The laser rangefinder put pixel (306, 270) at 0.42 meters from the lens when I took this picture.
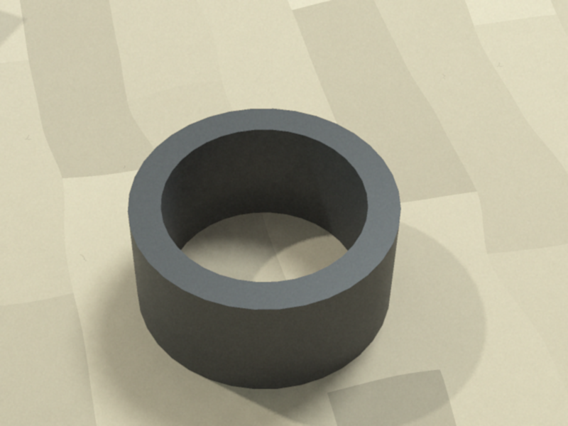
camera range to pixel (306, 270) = 0.42 meters
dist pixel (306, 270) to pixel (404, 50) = 0.13 meters
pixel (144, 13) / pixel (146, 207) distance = 0.16 meters
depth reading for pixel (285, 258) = 0.42 meters
